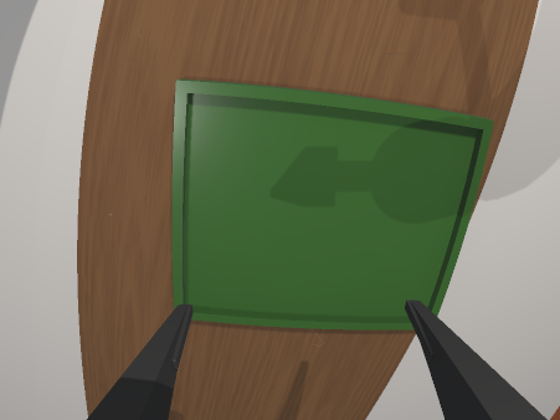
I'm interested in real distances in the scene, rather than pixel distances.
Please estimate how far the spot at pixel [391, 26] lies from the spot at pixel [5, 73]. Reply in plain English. Straight-line distance, the spot at pixel [391, 26] to the spot at pixel [5, 73]: 24.5 cm.
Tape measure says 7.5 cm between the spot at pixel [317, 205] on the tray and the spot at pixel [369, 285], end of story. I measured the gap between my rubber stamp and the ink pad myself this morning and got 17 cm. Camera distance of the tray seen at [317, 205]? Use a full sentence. In camera coordinates, the tray seen at [317, 205] has a depth of 25 cm.
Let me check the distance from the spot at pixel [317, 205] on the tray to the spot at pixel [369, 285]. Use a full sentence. Between the spot at pixel [317, 205] on the tray and the spot at pixel [369, 285], the distance is 7.5 cm.
